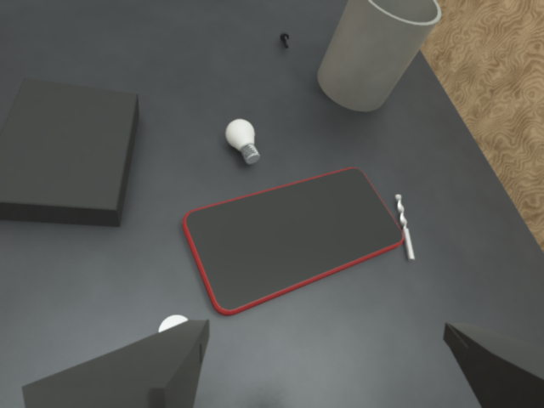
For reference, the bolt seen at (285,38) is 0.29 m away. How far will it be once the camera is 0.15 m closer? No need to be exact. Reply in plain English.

That comes to 0.14 m.

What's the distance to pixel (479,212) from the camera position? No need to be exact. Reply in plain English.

The depth is 0.25 m.

